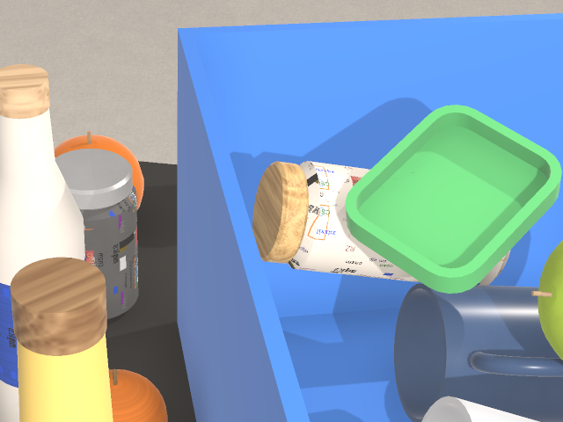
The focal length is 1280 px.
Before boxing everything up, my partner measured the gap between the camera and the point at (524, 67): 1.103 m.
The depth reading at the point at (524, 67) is 1.103 m.
